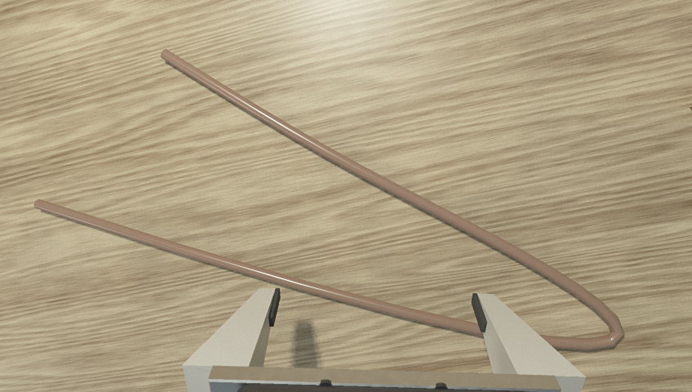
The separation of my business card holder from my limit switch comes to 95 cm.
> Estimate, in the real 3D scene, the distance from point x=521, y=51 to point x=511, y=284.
10.6 cm.
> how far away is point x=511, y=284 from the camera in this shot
20.5 cm.
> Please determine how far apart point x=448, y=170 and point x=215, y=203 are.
11.6 cm.
